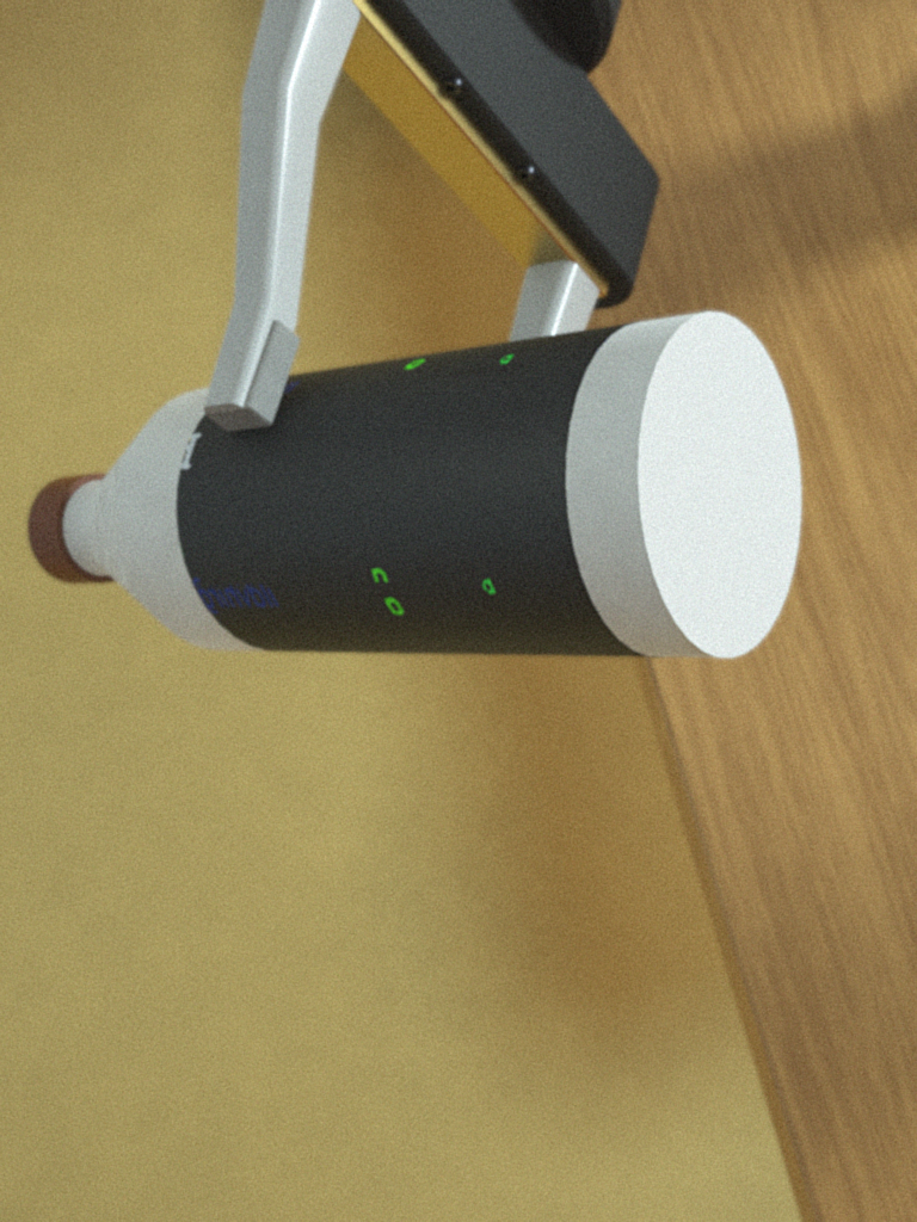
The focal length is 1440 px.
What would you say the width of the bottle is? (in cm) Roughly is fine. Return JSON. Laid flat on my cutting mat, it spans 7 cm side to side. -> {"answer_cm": 7}
